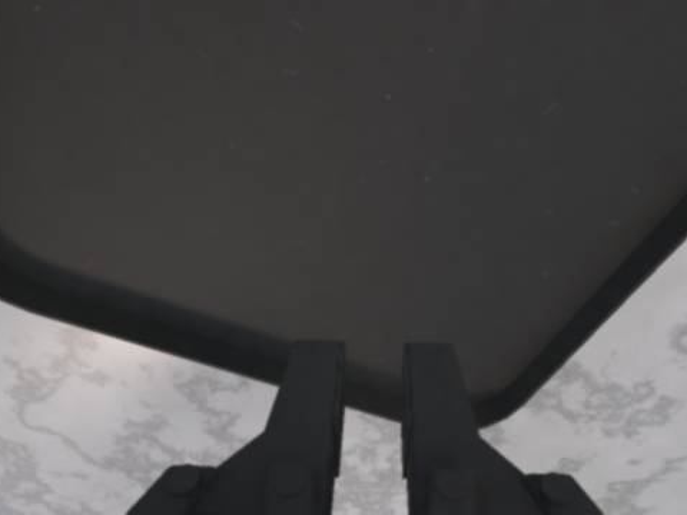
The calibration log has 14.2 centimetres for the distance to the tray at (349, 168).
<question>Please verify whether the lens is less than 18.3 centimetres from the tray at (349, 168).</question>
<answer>yes</answer>
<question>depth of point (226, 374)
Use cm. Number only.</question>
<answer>19.8</answer>
